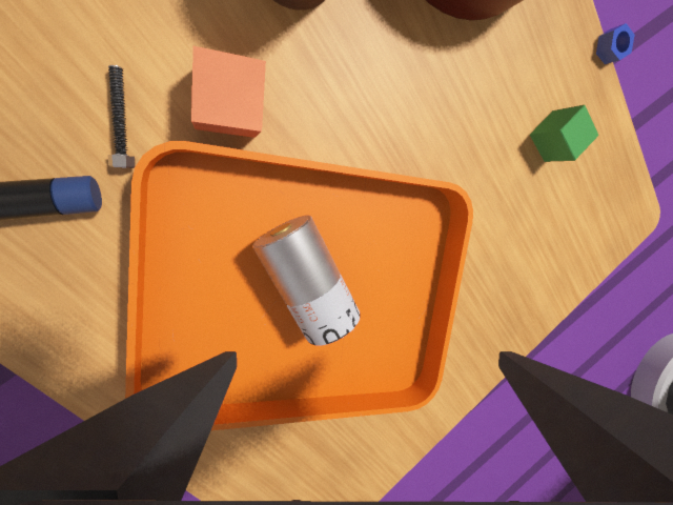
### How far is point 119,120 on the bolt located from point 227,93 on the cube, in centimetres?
5.2

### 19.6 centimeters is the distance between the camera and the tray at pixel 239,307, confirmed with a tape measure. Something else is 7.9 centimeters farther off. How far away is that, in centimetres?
27.5

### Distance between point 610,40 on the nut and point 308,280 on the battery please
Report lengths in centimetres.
25.2

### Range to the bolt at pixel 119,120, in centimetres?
15.8

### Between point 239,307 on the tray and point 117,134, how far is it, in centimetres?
10.1

